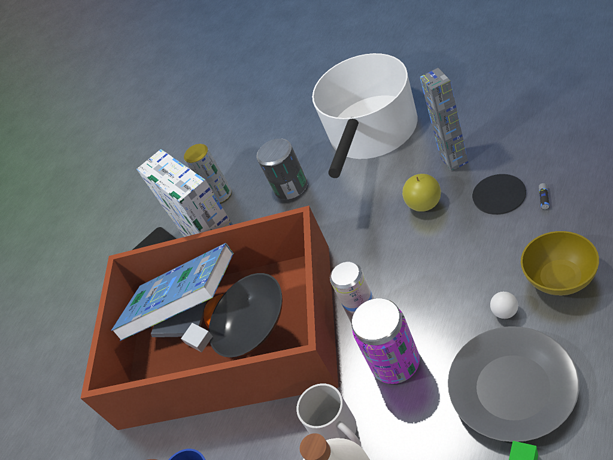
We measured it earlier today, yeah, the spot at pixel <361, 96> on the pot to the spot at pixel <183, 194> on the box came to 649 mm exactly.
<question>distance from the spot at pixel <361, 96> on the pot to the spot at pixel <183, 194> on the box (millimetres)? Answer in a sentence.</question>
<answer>Going straight from the spot at pixel <361, 96> on the pot to the spot at pixel <183, 194> on the box covers 649 mm.</answer>
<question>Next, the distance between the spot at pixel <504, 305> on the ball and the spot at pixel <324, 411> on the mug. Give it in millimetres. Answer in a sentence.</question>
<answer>Between the spot at pixel <504, 305> on the ball and the spot at pixel <324, 411> on the mug, the distance is 402 mm.</answer>
